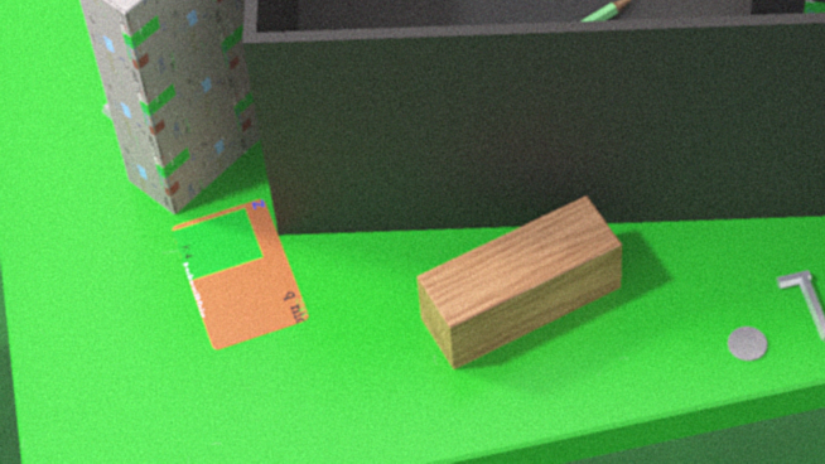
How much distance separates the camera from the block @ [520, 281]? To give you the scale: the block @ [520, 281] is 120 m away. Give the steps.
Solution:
120 m can't be right, so I'll go by the picture.
True size ≈ 5.3 cm
Endpoints: (500, 237), (542, 324)
Size in the image = √((542 - 500)² + (324 - 237)²) = 97 px
Focal length ≈ 2230 px
Depth = focal length · true size / size in the image = 2230 · 5.3 / 97 = 121.8 cm
